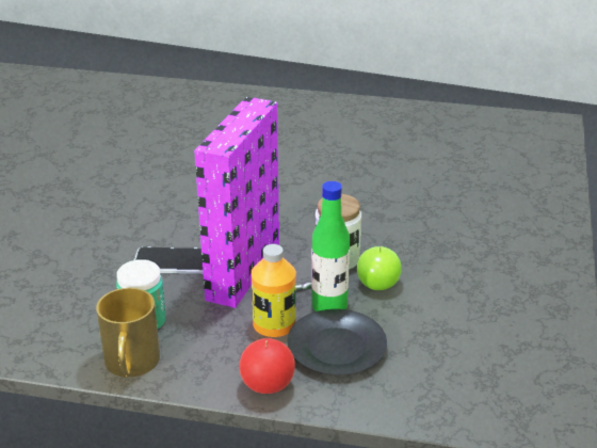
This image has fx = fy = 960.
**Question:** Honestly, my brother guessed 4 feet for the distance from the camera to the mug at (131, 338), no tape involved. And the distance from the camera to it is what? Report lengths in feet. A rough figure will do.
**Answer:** 5

